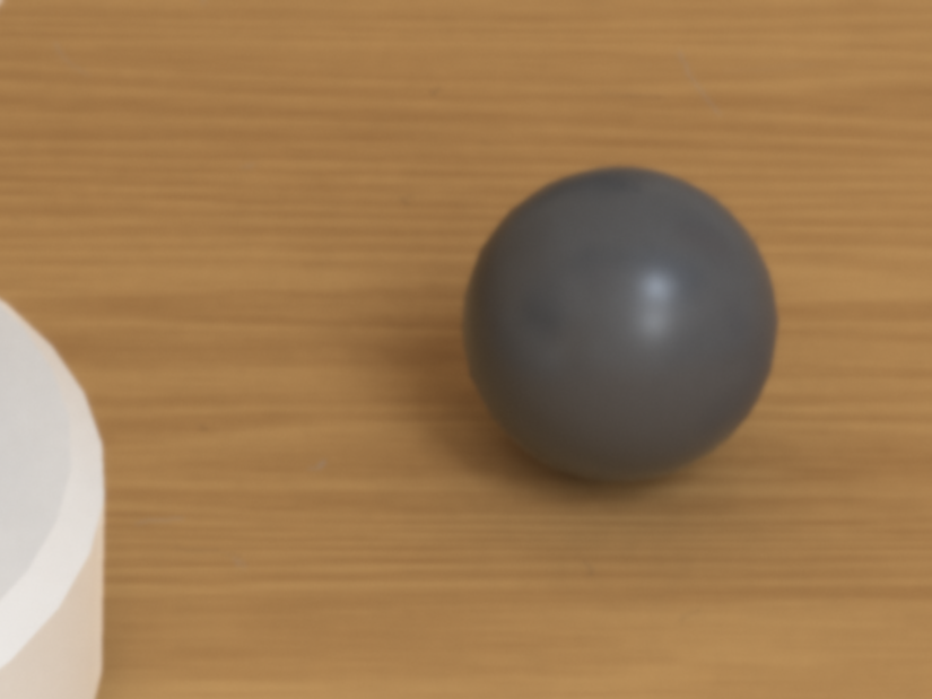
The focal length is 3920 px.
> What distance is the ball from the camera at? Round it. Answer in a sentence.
In camera coordinates, the ball has a depth of 51 centimeters.
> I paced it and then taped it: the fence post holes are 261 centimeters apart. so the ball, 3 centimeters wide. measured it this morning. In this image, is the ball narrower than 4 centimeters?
yes
